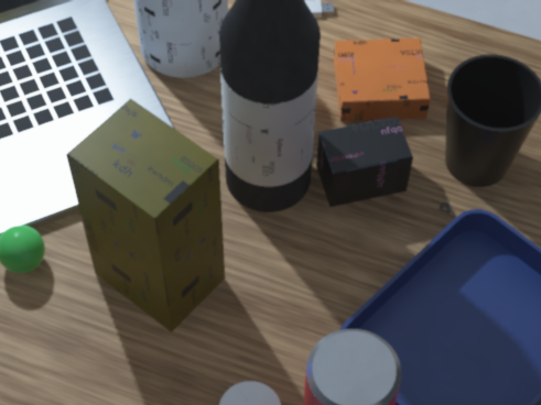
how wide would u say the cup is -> 74 mm
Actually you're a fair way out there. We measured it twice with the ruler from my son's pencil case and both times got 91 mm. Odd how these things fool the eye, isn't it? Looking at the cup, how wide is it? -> 91 mm
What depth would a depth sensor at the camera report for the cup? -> 1232 mm
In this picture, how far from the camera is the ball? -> 1133 mm
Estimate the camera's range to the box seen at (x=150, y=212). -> 962 mm
